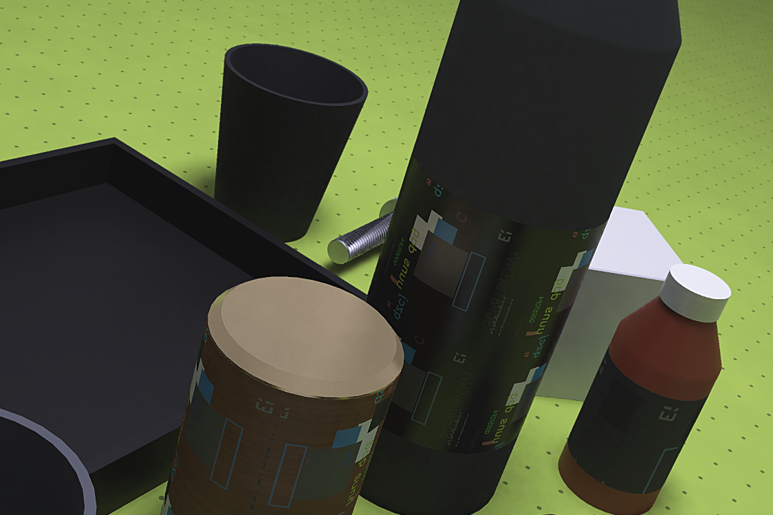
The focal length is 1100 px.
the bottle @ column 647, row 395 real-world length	0.13 m
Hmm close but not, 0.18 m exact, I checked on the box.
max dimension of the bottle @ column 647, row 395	0.18 m
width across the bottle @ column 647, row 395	0.07 m
